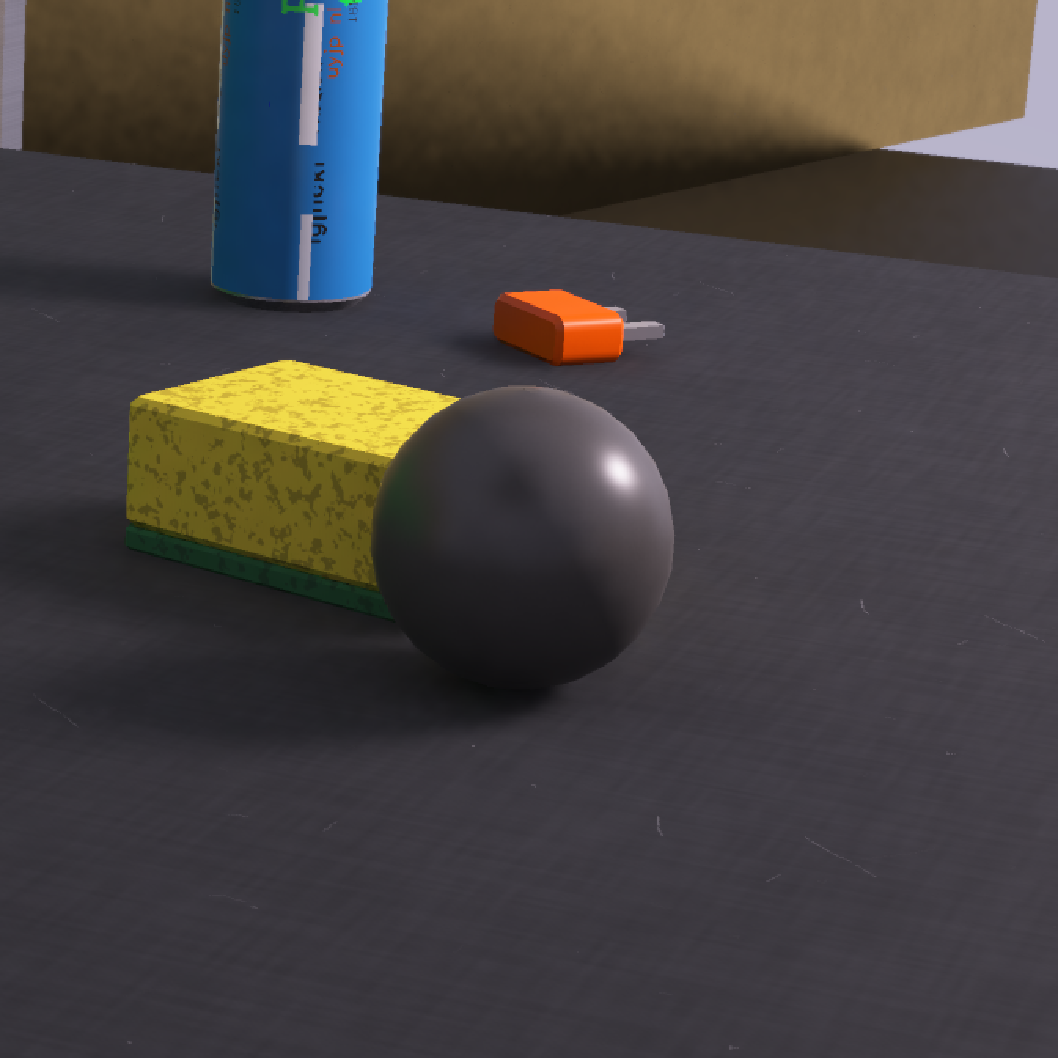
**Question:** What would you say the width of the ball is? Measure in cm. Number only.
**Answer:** 6.5

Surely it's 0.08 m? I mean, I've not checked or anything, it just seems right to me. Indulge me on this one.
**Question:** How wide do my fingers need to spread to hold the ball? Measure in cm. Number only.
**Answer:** 6.5

